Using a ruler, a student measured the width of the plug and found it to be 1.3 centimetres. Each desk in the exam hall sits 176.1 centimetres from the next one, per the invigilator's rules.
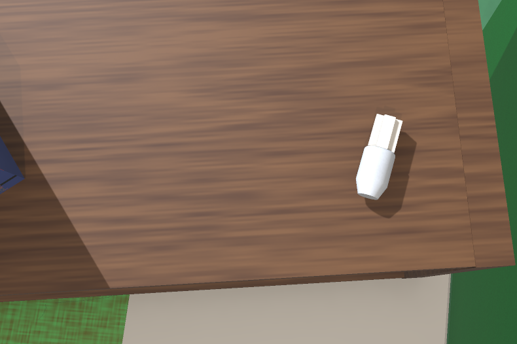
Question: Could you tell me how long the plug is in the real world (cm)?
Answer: 3.7 centimetres.

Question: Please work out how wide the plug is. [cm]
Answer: 1.3 centimetres.

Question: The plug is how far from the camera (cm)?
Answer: 24.7 centimetres.

